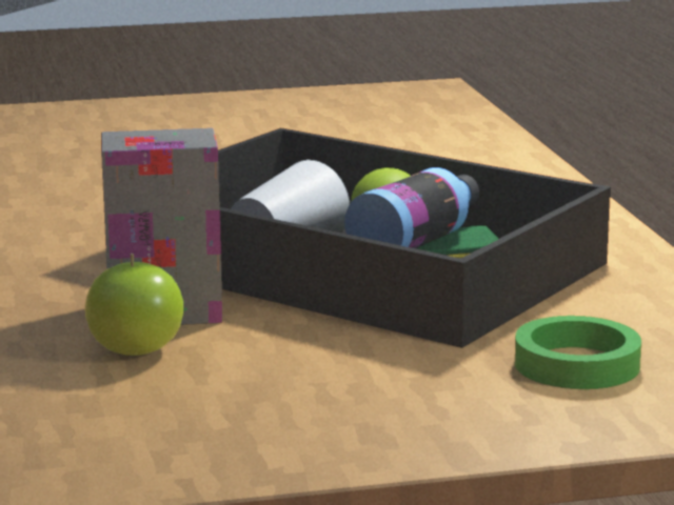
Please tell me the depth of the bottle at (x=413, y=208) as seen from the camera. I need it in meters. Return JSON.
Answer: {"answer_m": 1.6}
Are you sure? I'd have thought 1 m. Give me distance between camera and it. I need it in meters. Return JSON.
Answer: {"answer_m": 1.6}
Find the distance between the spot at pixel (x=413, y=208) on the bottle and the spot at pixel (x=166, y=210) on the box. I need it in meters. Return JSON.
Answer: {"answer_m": 0.2}
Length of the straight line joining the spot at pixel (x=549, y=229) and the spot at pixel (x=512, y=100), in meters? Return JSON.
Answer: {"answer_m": 3.5}
